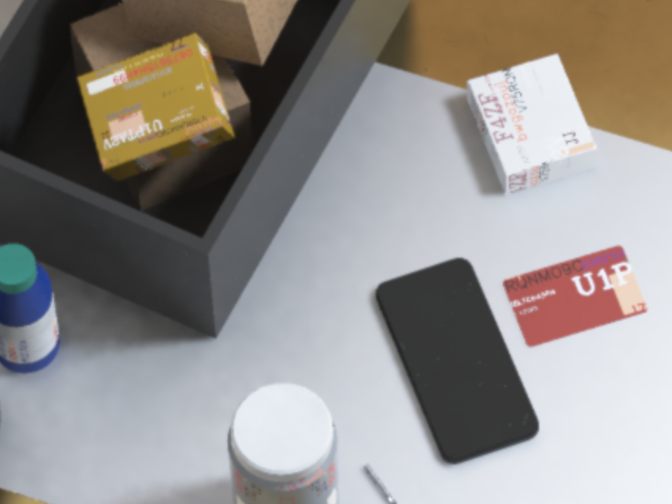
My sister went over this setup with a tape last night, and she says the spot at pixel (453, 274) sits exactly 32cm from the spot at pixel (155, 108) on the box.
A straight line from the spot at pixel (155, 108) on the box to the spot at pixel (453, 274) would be 32cm long.
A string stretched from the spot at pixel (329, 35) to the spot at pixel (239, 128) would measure 13cm.
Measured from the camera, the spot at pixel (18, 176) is 414cm away.
